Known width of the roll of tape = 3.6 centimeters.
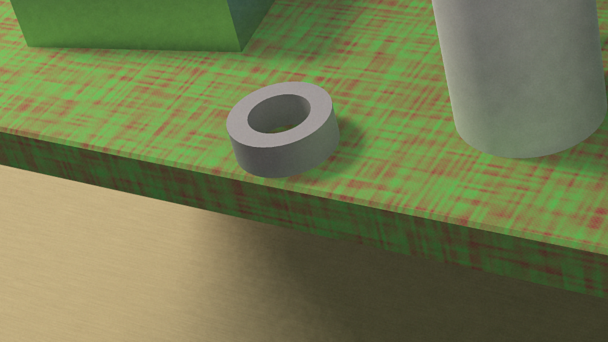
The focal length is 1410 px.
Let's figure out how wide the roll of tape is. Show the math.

Actual span ≈ 3.6 cm (from the question)
No estimate is needed, so the answer is 3.6 cm.
